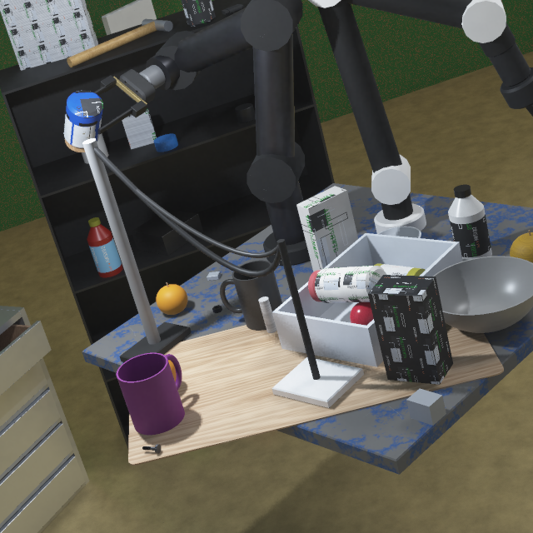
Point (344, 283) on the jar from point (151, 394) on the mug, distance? around 0.38 metres
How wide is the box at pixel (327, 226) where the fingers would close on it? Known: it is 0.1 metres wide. 0.1 metres
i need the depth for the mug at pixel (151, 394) around 1.82 metres
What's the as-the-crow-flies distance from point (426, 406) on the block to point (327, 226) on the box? around 0.54 metres
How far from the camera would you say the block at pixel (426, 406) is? around 1.66 metres
